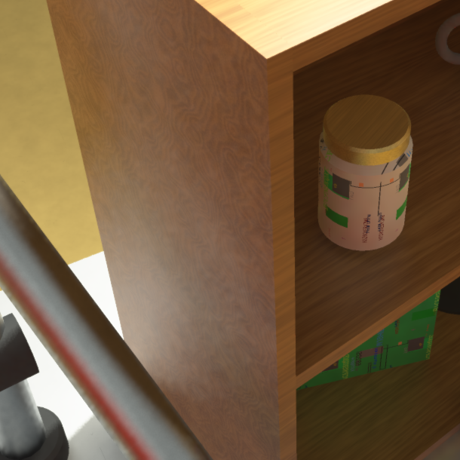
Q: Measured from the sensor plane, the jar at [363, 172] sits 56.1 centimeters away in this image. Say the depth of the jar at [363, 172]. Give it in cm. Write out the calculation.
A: Distance from the camera = 56.1 cm (given)
So the depth is 56.1 cm.
